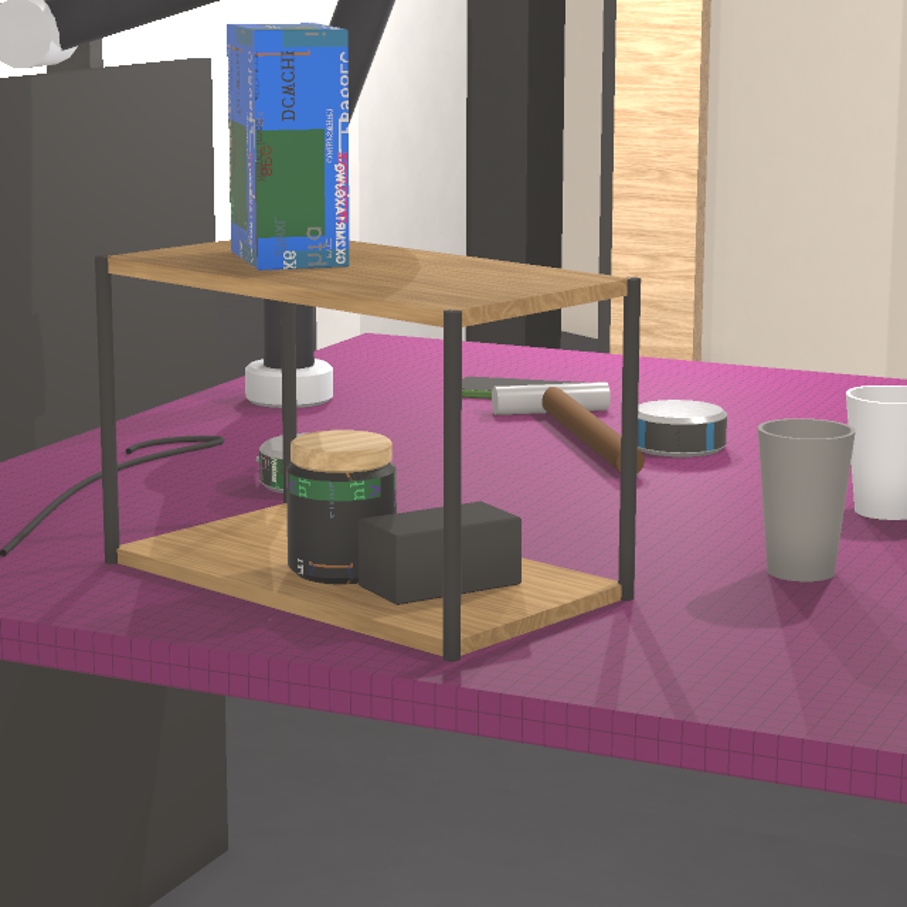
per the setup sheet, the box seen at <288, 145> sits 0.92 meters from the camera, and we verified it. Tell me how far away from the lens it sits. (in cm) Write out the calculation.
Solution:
Depth ≈ 92.0 cm (from the question)
Answer: 92.0 cm
